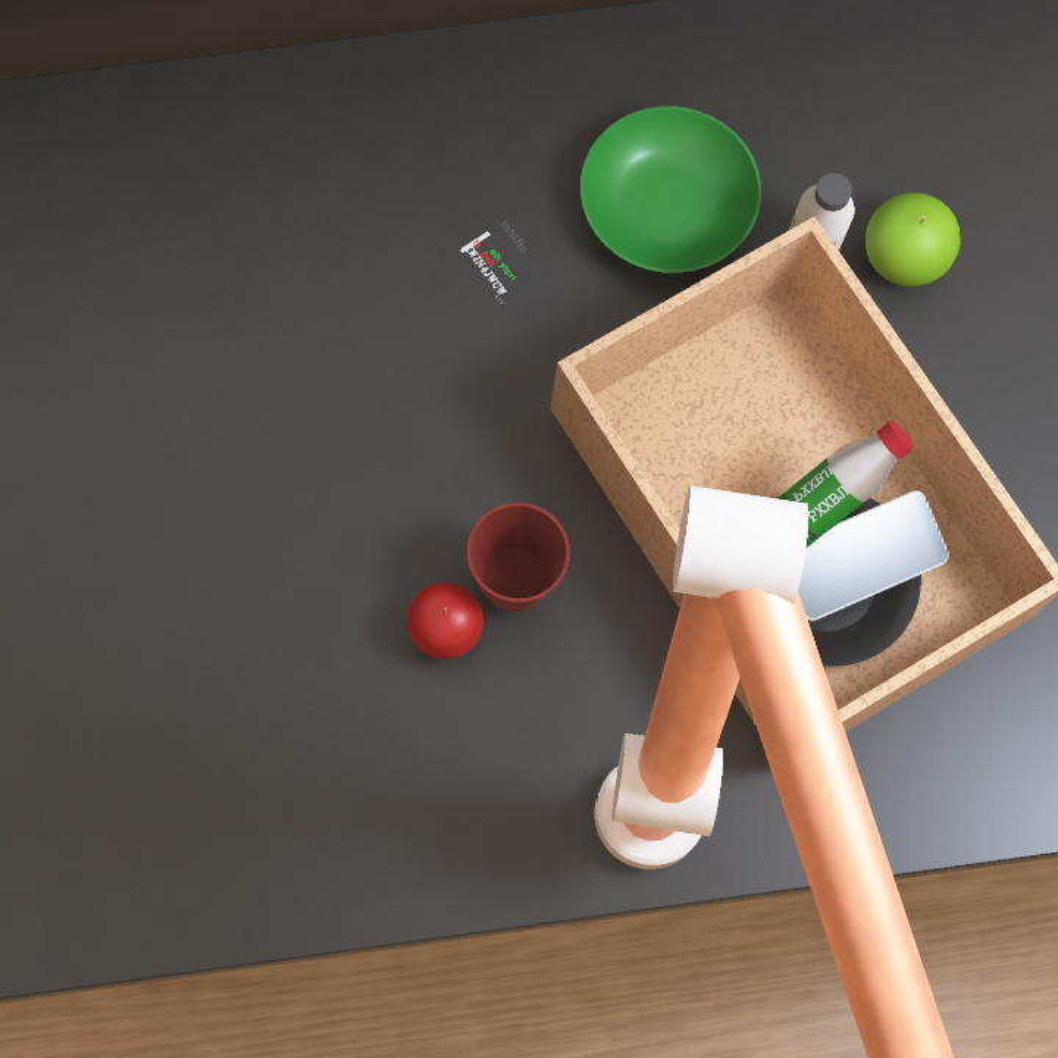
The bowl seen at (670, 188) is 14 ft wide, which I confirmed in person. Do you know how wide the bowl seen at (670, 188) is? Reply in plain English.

Roughly 0.5 ft. The 14 ft figure must have the wrong number or unit.

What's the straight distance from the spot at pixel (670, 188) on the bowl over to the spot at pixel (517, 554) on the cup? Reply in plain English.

1.2 ft or so.

